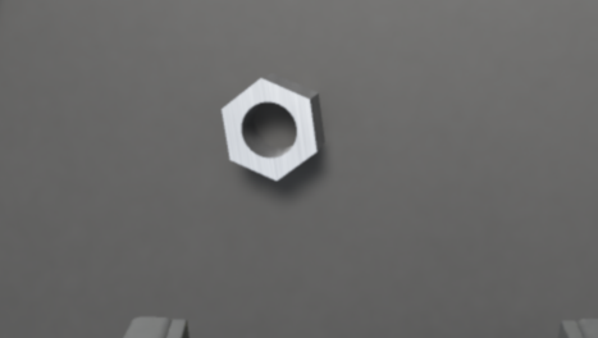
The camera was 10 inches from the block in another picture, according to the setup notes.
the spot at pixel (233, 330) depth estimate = 9 inches
